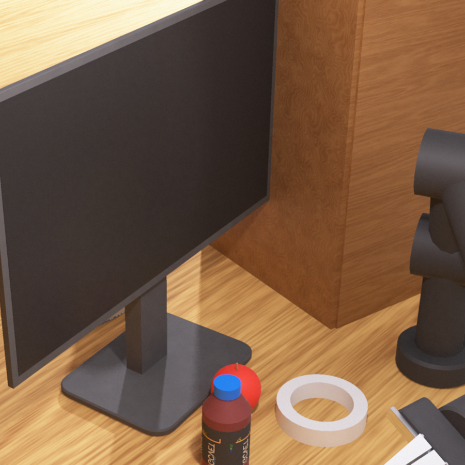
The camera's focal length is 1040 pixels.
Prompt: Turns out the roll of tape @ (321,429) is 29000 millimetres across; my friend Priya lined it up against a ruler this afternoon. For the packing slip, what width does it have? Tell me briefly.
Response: It looks closer to 108 millimetres, so I'd double-check that 29000 millimetres.

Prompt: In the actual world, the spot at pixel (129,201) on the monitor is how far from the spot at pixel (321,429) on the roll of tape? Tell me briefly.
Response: Approximately 345 millimetres.

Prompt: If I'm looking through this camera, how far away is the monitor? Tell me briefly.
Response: Looks like 1174 millimetres.

